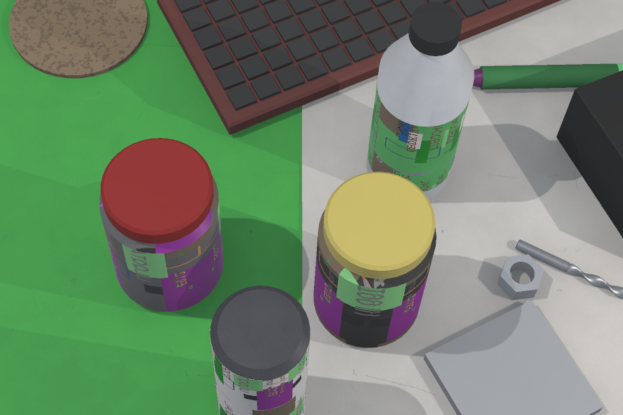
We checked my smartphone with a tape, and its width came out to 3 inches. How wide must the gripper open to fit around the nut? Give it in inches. About 1 inch
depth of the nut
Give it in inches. About 31.4 inches
